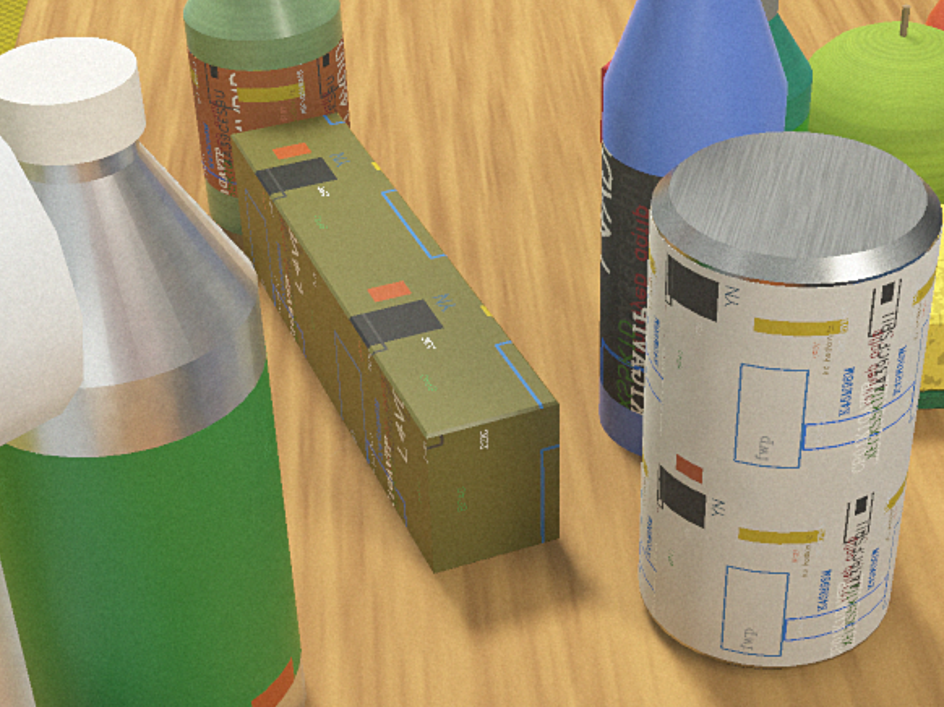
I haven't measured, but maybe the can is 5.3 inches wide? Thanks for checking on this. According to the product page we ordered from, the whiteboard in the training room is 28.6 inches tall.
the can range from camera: 16.6 inches
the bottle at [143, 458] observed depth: 15.3 inches
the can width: 2.5 inches
